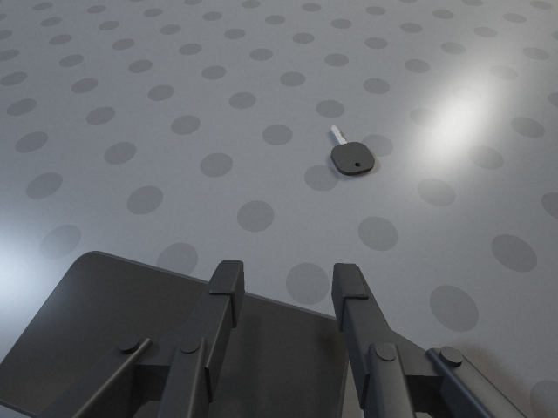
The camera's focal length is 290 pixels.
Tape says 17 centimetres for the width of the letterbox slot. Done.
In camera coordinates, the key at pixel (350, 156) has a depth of 19.9 centimetres.
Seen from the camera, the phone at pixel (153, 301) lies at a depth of 14.1 centimetres.
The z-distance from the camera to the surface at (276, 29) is 31.1 centimetres.
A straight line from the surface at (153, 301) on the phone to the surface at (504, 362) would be 16.7 centimetres long.
